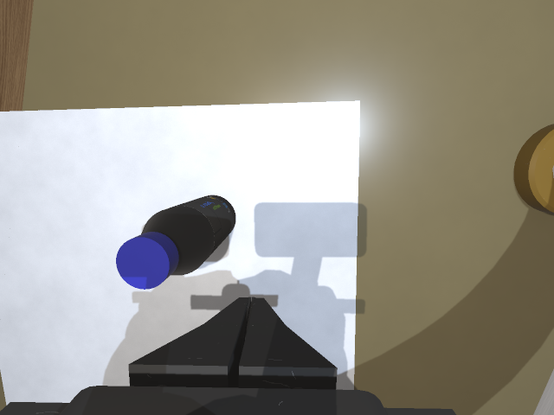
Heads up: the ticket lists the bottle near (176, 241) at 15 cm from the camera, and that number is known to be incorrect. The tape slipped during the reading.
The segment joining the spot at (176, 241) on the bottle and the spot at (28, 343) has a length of 31 cm.
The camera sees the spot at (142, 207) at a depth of 29 cm.
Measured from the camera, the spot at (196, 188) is 29 cm away.
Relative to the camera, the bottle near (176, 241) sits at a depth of 17 cm.
